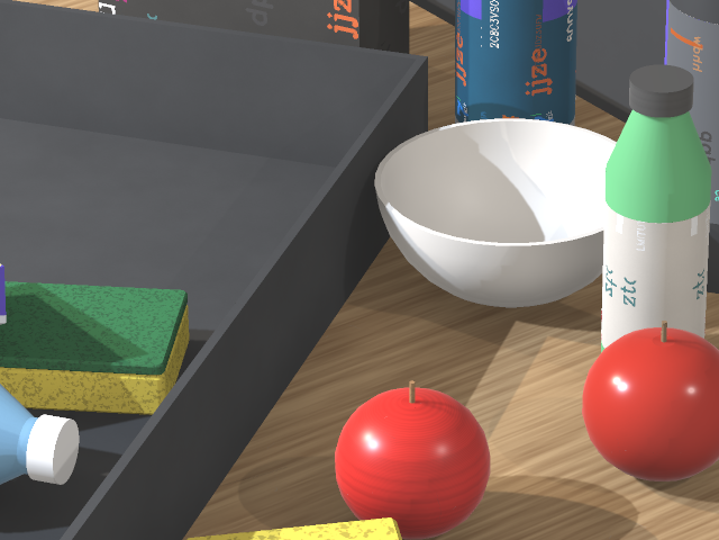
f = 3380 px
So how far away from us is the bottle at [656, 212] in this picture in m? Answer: 1.59 meters
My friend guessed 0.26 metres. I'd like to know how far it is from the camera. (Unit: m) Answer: 1.59 meters
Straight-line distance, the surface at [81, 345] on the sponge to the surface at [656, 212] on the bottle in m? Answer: 0.28 meters
